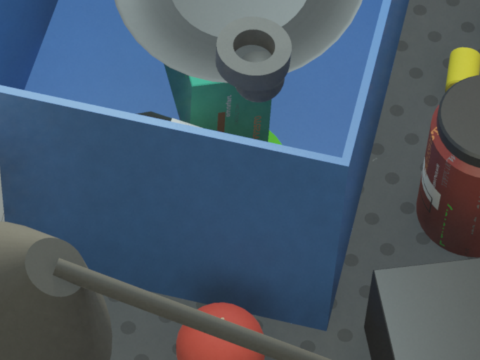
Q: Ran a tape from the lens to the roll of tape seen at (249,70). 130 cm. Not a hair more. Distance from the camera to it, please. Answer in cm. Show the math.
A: Depth ≈ 130.0 cm (from the question)
Answer: 130.0 cm
